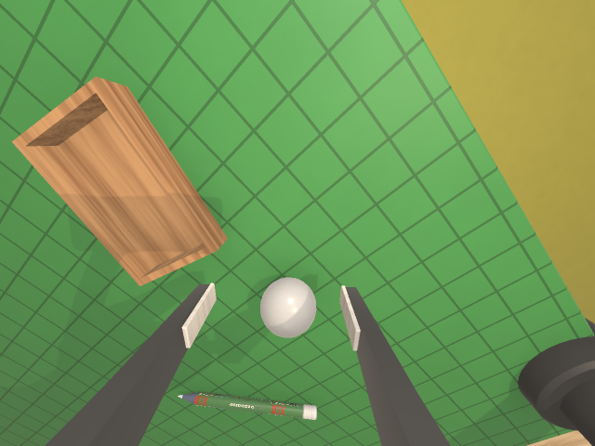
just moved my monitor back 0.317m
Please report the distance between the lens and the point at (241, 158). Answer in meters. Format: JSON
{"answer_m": 0.135}
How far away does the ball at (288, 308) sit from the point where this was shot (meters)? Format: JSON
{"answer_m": 0.132}
